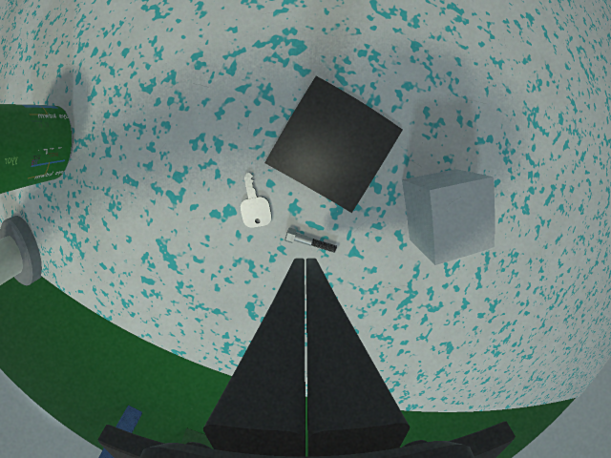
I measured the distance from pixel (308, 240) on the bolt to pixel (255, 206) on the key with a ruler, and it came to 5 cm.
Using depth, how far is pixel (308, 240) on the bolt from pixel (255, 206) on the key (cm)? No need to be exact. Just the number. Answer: 5
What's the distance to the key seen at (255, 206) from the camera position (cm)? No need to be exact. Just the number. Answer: 21
